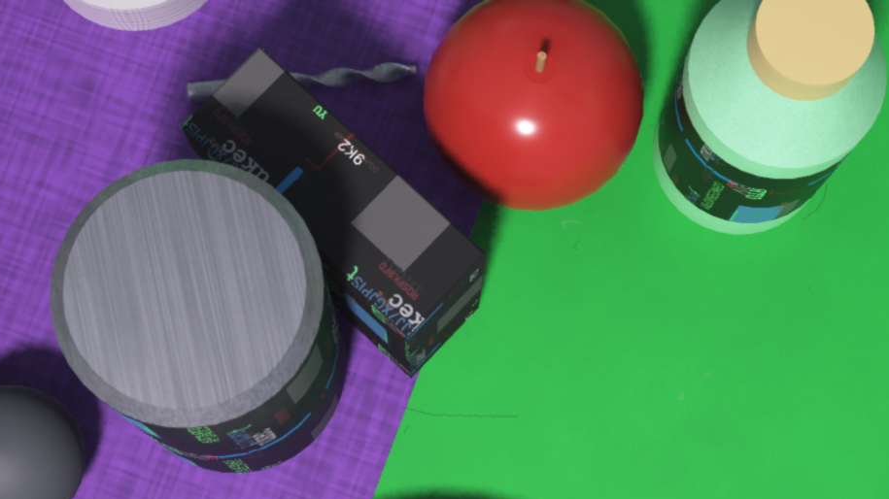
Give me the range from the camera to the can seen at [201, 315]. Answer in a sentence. It's about 414 mm away.
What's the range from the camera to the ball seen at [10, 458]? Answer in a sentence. It's roughly 488 mm from the lens.
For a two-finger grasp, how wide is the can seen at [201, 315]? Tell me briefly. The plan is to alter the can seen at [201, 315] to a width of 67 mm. Somewhere near 65 mm.
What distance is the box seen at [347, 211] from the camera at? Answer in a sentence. The box seen at [347, 211] sits about 464 mm away.
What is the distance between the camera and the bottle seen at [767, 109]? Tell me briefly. Somewhere near 456 mm.
